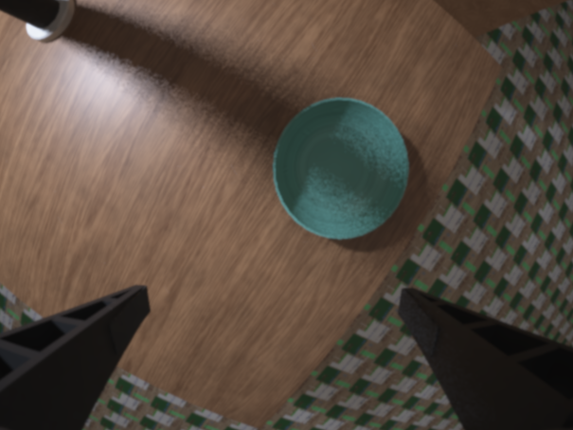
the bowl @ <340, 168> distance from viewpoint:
42 cm.
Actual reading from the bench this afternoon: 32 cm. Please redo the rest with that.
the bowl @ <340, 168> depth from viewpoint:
32 cm.
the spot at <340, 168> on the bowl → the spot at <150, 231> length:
22 cm.
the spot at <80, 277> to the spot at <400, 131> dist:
42 cm.
